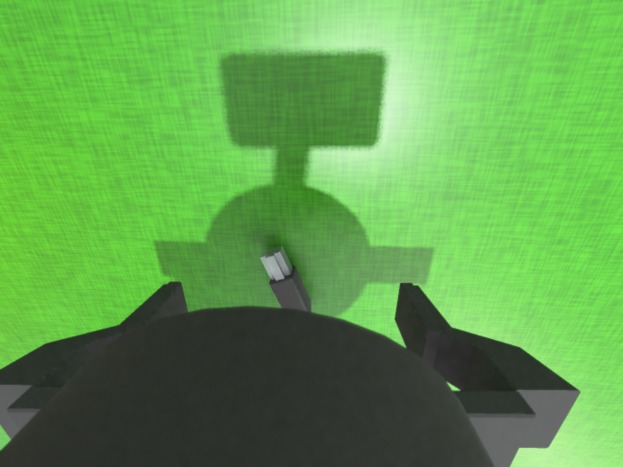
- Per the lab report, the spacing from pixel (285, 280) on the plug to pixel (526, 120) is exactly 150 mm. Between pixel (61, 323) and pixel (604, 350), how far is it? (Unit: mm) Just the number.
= 411
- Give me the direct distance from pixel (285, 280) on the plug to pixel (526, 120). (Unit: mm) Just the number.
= 150
